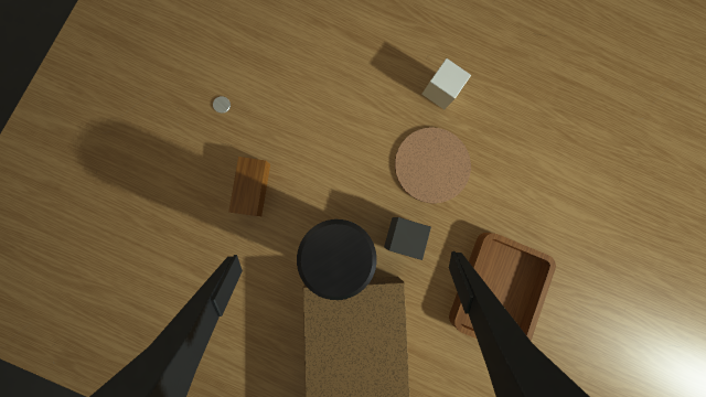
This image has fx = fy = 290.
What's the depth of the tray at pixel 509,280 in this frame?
around 14.2 inches
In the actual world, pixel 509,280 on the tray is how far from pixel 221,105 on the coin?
around 16.5 inches
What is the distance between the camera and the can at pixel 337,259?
around 9.2 inches
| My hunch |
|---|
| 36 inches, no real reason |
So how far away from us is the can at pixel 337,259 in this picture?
around 9.2 inches
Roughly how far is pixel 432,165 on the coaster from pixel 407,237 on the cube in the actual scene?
around 4.1 inches
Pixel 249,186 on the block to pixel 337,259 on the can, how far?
around 6.2 inches
